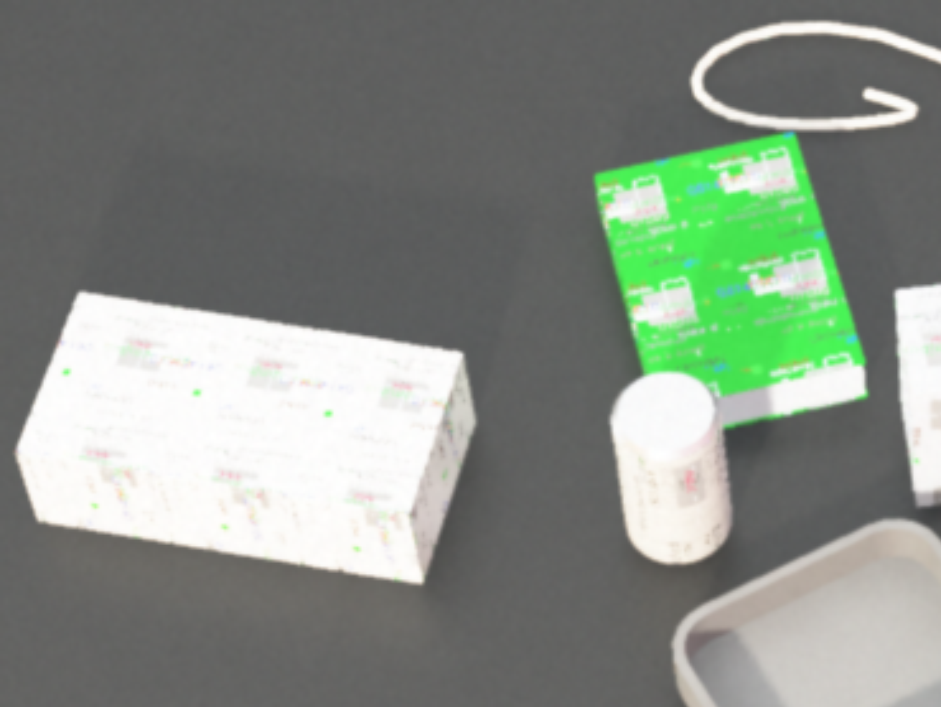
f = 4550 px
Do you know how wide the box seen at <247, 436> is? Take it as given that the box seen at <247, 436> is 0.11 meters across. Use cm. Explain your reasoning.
Physical size ≈ 11.0 cm, as given
There's nothing to calculate: the width is 11.0 cm.
